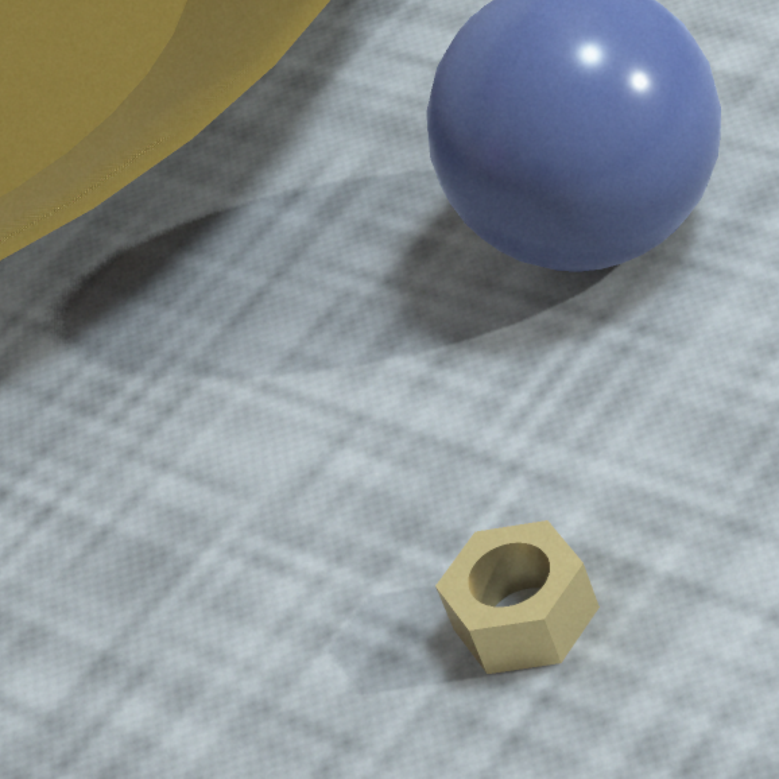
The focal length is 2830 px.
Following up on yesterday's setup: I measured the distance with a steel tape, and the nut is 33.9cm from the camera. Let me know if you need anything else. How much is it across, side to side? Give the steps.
Depth: about 33.9 cm, as given
Endpoints: (452, 623), (585, 569)
Size in the image = sqrt((585 - 452)^2 + (623 - 569)^2) = 144 px
Physical size = depth * size in the image / focal length = 33.9 * 144 / 2830 = 1.7 cm
